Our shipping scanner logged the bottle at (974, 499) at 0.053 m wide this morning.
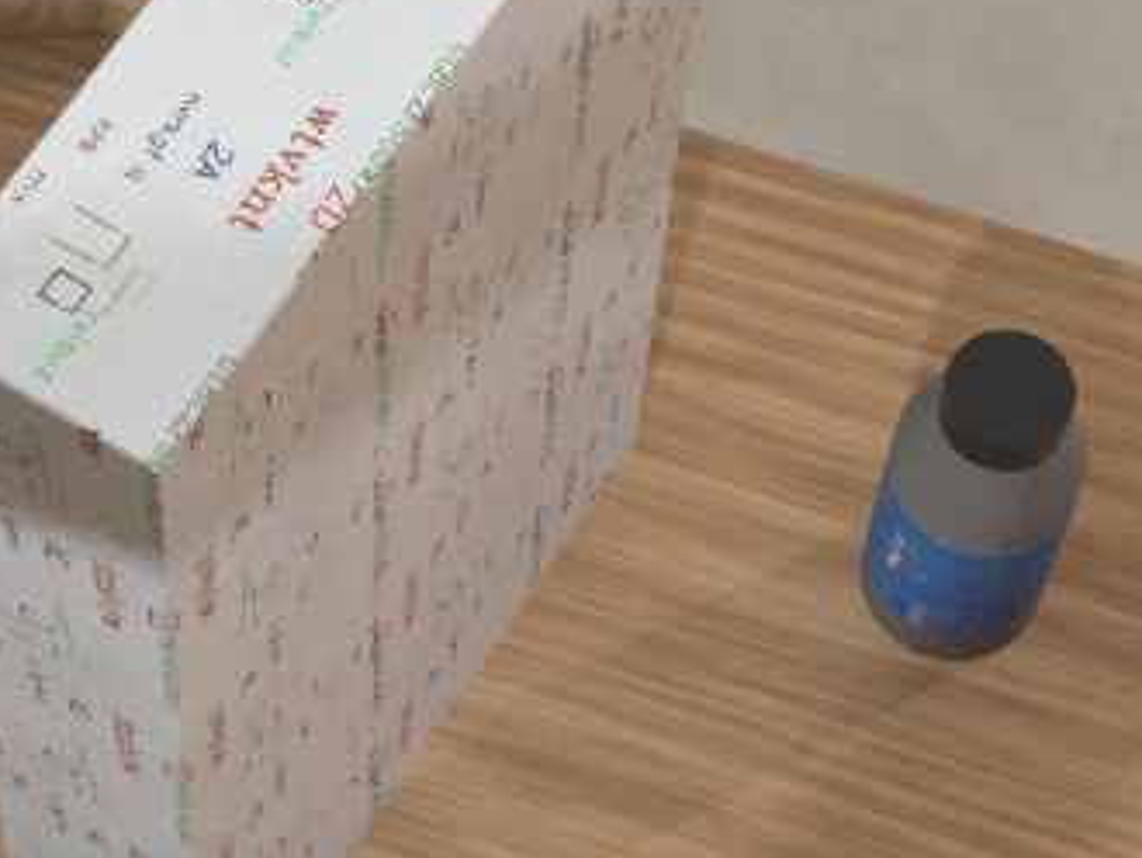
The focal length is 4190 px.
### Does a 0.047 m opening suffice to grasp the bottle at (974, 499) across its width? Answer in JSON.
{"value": false}

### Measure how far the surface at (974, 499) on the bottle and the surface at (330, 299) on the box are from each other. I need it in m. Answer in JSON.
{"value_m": 0.336}

